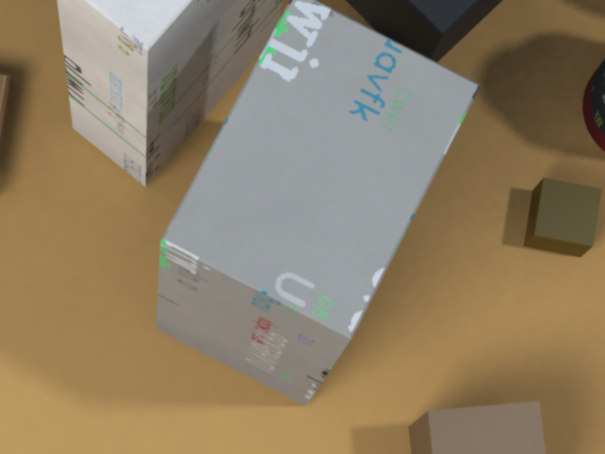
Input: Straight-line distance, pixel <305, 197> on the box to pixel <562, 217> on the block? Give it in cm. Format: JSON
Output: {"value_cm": 19.1}
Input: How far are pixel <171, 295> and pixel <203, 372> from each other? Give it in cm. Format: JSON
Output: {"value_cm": 9.3}
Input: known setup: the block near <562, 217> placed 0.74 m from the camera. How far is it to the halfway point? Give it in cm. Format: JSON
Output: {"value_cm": 37}
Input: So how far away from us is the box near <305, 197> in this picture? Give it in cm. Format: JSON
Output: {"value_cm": 58.9}
